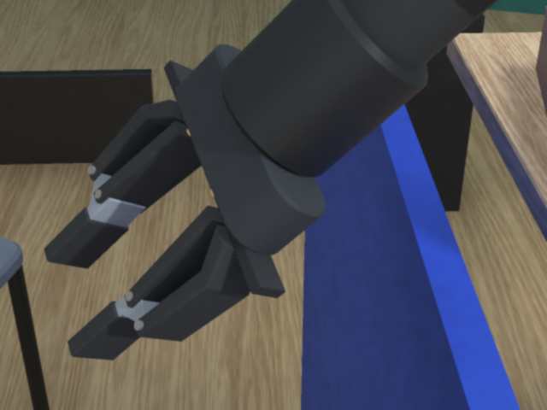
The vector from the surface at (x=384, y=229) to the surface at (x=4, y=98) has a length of 2.07 metres.
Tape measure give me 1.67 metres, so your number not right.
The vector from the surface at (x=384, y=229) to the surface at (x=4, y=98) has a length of 1.67 metres.
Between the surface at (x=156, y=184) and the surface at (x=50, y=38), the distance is 2.51 metres.
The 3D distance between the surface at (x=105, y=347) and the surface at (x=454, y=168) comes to 1.56 metres.
